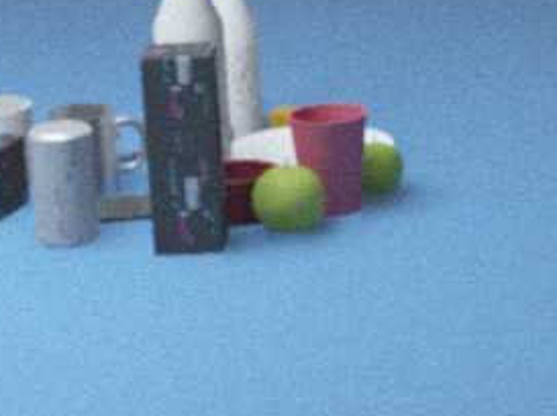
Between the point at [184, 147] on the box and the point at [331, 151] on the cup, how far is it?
0.18 m.
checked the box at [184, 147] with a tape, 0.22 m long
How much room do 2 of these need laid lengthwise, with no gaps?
0.44 m.
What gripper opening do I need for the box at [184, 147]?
0.08 m.
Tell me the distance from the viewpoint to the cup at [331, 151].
3.22 m.
